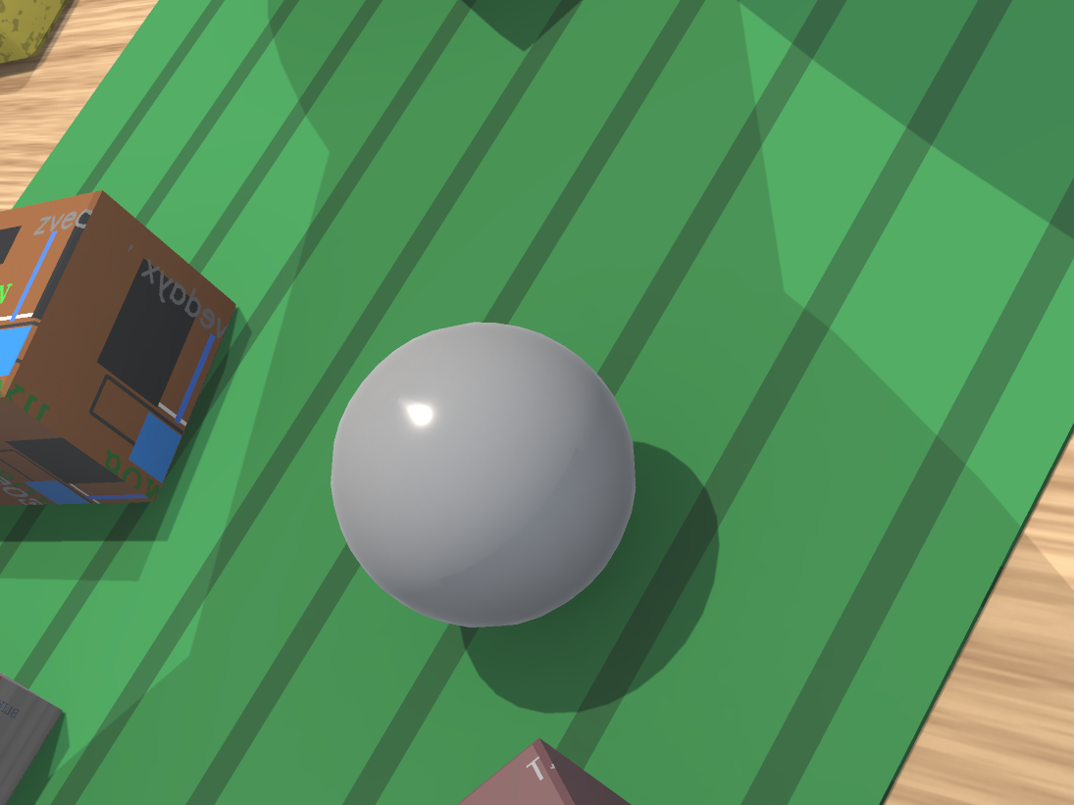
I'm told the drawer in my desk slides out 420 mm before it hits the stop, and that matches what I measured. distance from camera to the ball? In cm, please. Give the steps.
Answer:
True size ≈ 4.1 cm
Endpoints: (332, 475), (635, 475)
Apparent size = 635 - 332 = 303 px
Focal length ≈ 1670 px
Depth = focal length · true size / apparent size = 1670 · 4.1 / 303 = 22.6 cm
